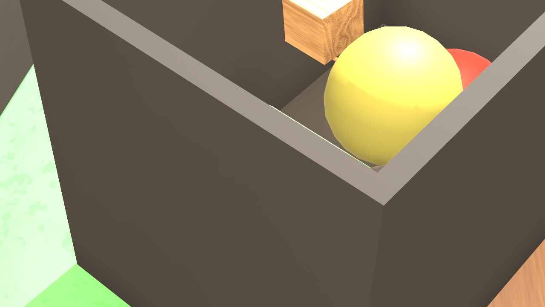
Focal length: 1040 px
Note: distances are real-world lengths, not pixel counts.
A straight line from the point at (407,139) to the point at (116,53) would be 173mm long.
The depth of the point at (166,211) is 492mm.
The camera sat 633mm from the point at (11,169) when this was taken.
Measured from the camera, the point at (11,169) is 633mm away.
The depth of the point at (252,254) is 435mm.
